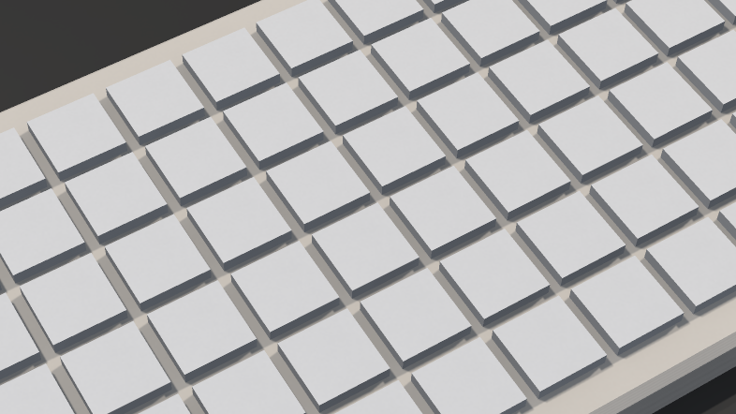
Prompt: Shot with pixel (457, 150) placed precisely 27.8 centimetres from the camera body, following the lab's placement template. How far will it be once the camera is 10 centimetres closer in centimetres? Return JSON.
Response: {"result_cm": 17.8}

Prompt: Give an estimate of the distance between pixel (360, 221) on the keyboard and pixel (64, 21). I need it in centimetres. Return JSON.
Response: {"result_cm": 8.1}

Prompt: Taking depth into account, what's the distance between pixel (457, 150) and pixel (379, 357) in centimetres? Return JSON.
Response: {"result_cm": 4.3}

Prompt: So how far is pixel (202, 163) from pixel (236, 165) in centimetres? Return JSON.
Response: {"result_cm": 0.6}

